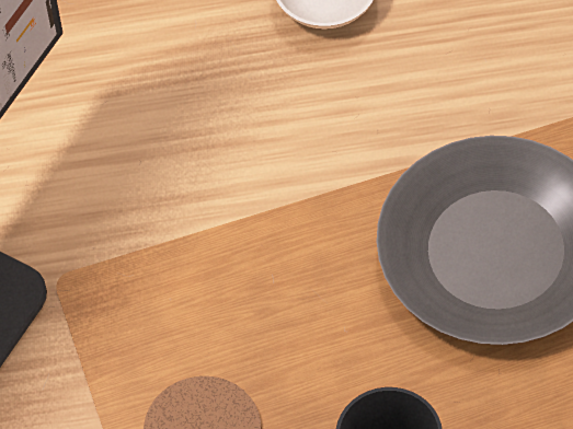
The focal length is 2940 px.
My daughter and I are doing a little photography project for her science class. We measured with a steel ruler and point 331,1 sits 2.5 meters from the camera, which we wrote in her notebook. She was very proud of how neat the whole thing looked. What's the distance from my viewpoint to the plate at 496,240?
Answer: 2.4 meters
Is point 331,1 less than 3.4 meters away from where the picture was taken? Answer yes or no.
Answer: yes
